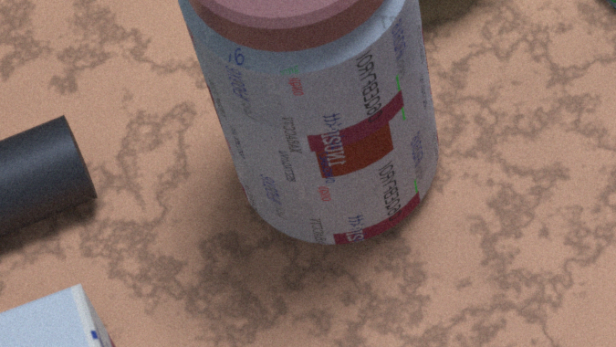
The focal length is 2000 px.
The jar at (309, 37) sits 48.8 cm from the camera.
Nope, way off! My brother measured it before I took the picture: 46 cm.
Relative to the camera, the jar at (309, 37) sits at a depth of 46 cm.
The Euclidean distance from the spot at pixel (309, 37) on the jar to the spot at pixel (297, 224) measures 9.7 cm.
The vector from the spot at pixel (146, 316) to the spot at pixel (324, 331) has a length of 5 cm.
